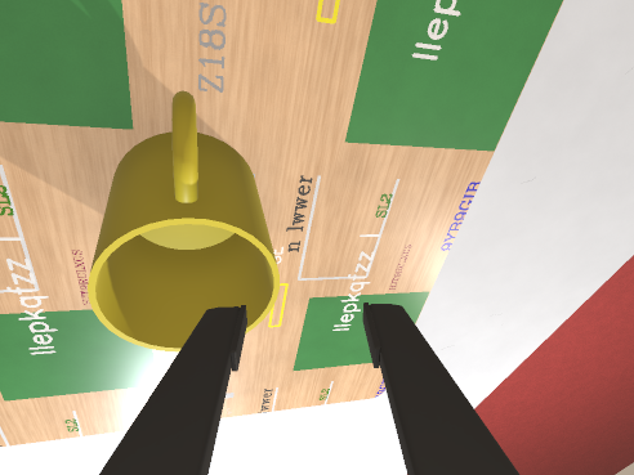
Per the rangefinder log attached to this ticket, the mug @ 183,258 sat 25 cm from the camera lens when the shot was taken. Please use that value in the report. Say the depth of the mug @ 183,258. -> 25 cm
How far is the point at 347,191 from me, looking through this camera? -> 26 cm
